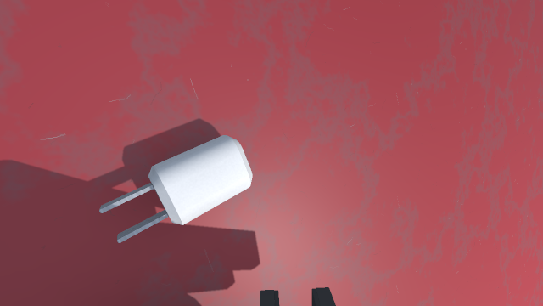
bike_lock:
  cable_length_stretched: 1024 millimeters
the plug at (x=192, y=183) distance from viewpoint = 96 millimeters
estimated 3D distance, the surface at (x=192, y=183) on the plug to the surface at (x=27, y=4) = 81 millimeters
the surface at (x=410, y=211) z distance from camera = 207 millimeters
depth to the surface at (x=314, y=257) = 156 millimeters
